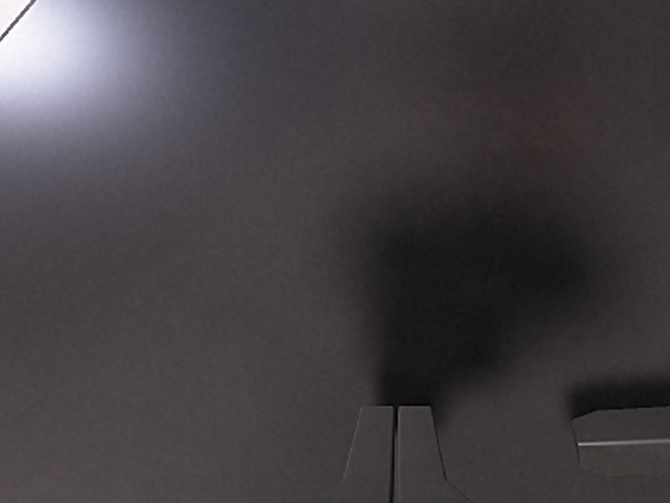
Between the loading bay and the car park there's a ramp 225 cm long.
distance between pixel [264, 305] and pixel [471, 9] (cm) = 8
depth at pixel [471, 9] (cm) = 8
